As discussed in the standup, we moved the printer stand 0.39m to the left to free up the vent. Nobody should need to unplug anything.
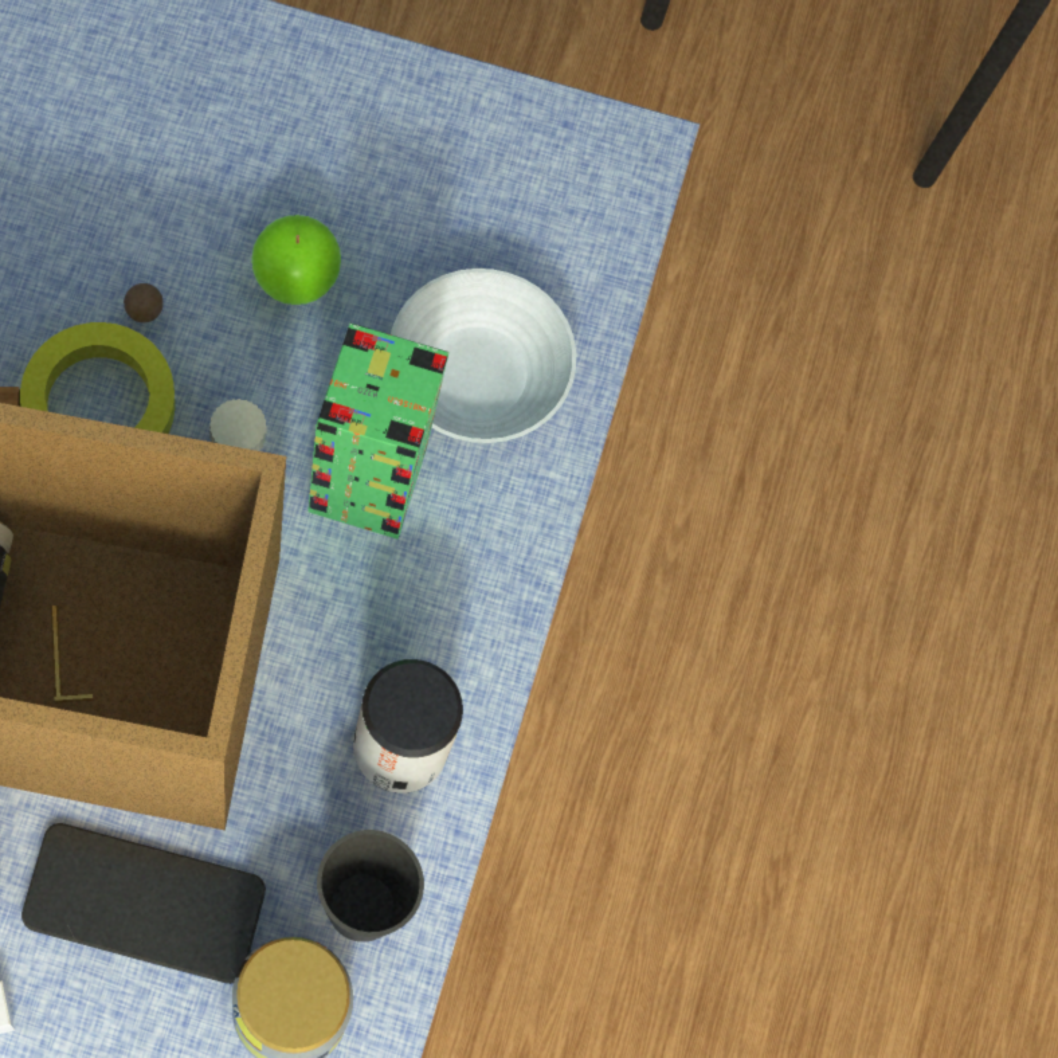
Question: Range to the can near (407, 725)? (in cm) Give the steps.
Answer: Real size ≈ 6.2 cm
Edges: (360, 714), (454, 737)
Size in pixels = √((454 - 360)² + (737 - 714)²) = 97 px
Focal length ≈ 2310 px
Distance = focal length · real size / size in pixels = 2310 · 6.2 / 97 = 147.6 cm
